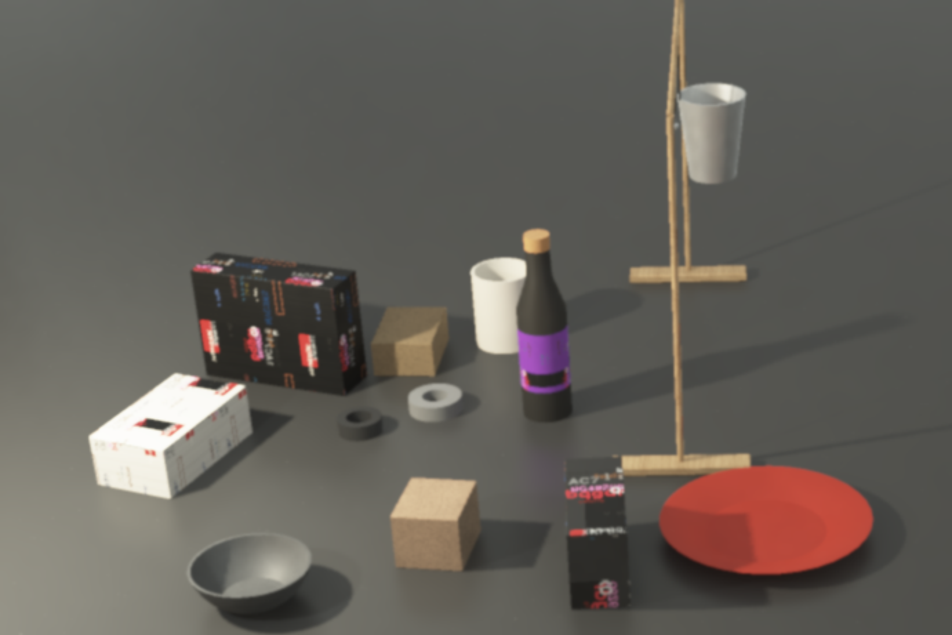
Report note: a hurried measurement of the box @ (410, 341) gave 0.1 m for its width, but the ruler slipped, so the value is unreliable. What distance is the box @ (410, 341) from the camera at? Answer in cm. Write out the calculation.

Physical span ≈ 9.9 cm
Edges: (373, 340), (447, 340)
Apparent span = 447 - 373 = 74 px
Focal length ≈ 2070 px
Depth = focal length × physical span / apparent span = 2070 × 9.9 / 74 = 276.9 cm
